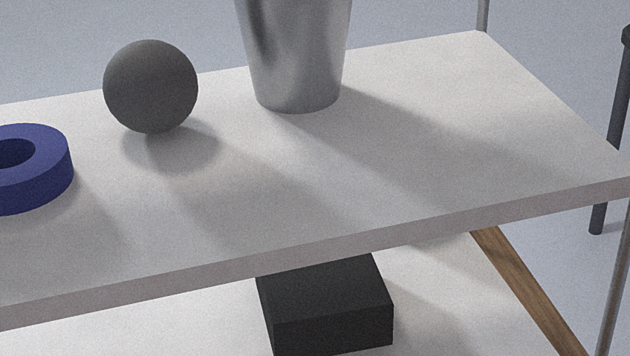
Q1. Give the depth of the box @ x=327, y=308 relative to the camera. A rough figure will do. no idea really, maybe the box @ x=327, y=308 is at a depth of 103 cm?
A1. 59 cm

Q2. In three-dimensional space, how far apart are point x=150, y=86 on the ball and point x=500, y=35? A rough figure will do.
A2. 226 cm

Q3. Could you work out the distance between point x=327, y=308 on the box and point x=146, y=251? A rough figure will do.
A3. 20 cm

